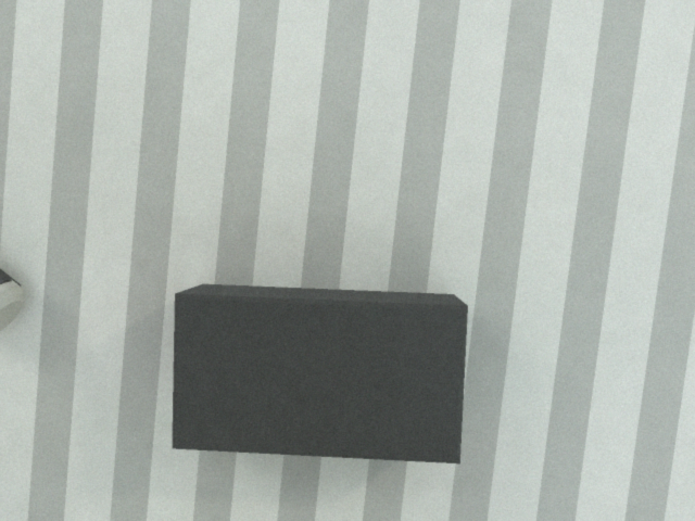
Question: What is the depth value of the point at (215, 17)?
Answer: The point at (215, 17) sits about 17 cm away.

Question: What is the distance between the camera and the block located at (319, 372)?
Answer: I'd estimate 15 cm.

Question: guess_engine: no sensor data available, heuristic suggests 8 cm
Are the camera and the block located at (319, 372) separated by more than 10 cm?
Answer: yes

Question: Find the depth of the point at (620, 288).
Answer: It's roughly 17 cm from the lens.

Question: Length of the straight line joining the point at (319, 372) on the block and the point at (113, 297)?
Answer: About 7 cm, straight-line.

